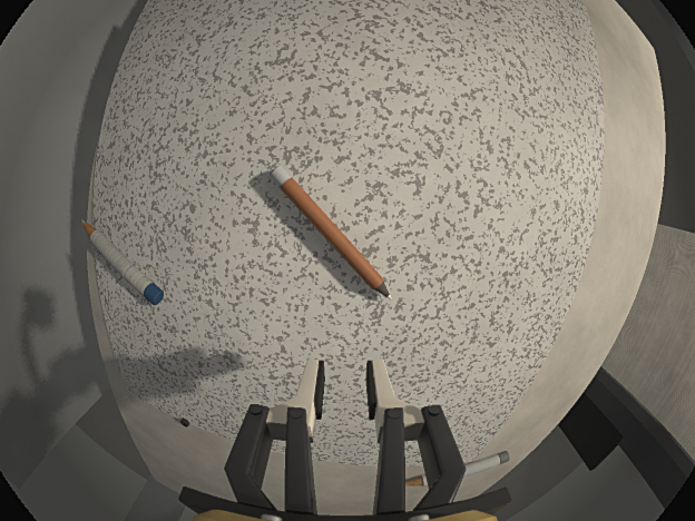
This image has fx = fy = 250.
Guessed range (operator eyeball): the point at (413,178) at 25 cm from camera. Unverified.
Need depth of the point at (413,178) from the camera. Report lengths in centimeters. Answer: 13.4 cm
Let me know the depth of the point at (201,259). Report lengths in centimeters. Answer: 14.8 cm
